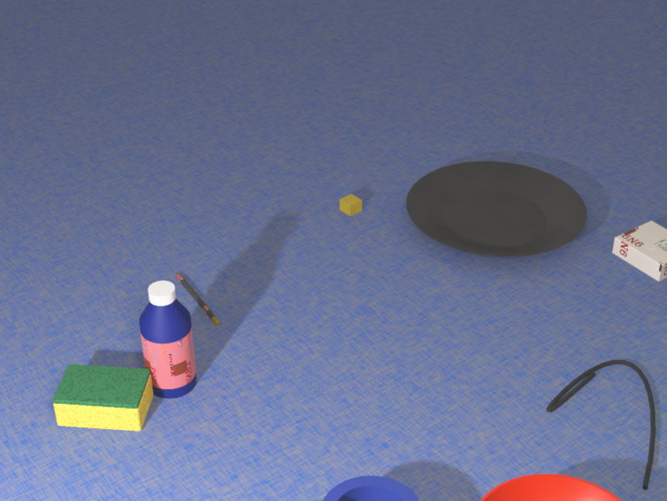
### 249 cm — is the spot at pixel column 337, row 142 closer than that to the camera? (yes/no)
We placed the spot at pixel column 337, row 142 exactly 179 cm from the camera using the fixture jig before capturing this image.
Yes.

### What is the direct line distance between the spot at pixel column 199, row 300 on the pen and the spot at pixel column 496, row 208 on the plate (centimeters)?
48 cm.

